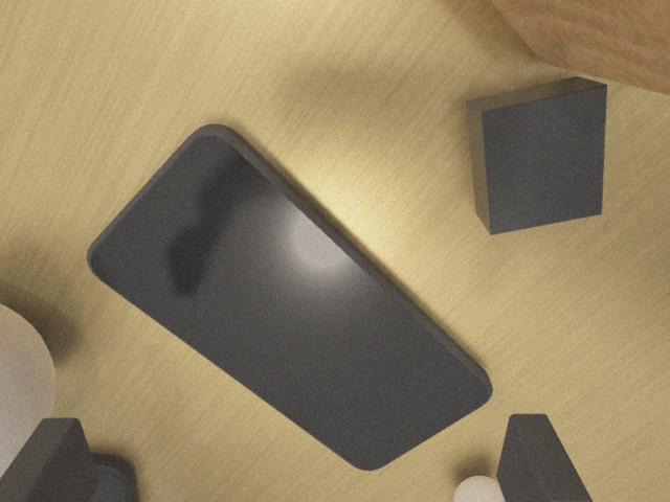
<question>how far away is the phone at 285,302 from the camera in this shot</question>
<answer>Approximately 6.2 inches</answer>
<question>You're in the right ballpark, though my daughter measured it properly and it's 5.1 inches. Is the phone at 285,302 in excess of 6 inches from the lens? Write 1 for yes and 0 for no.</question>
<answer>0</answer>
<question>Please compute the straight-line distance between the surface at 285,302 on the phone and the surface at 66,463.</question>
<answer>Approximately 2.4 inches</answer>
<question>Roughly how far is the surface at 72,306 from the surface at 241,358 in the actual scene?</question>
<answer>Approximately 2.1 inches</answer>
